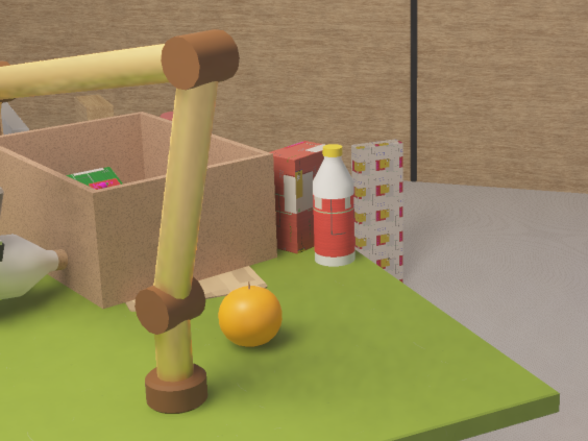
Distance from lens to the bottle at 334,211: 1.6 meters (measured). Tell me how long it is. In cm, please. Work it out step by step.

Distance = 160.0 cm (as stated)
Edge pixels: (333, 144), (333, 265)
Apparent size = 265 - 144 = 121 px
Focal length ≈ 1050 px
Actual size = distance * apparent size / focal length = 160.0 * 121 / 1050 = 18.4 cm
